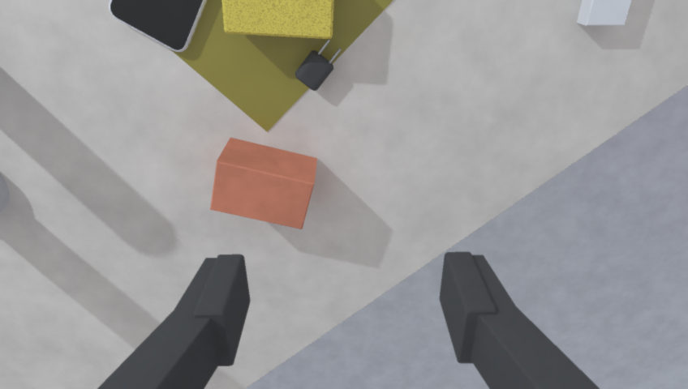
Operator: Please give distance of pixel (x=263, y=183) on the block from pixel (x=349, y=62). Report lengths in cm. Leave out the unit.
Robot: 14
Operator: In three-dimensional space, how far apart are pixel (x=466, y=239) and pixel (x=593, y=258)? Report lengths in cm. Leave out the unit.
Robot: 42.2
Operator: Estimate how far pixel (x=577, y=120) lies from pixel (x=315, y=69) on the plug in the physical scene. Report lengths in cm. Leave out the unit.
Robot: 27
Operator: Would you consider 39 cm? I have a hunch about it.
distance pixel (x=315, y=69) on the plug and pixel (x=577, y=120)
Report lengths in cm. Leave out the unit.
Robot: 27
